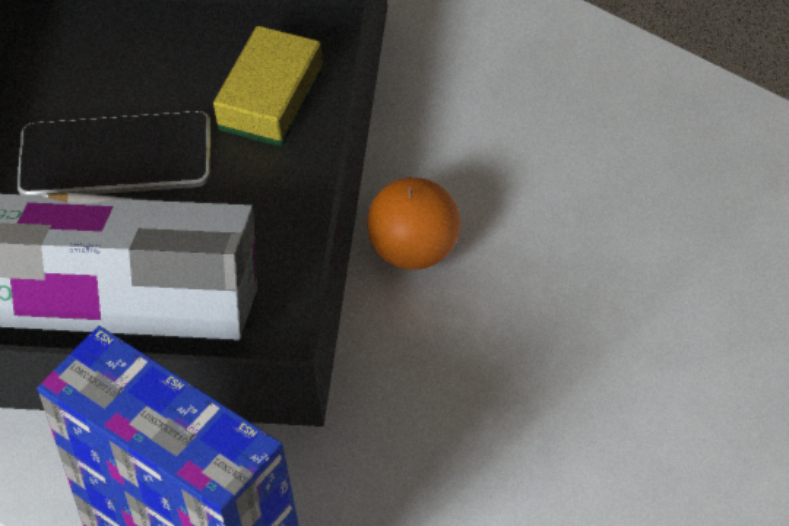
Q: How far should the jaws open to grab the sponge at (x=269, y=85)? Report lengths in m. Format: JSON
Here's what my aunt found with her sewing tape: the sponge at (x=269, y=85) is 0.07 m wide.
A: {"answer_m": 0.07}
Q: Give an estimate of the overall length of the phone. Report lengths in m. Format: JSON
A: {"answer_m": 0.17}
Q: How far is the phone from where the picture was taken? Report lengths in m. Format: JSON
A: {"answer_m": 2.17}
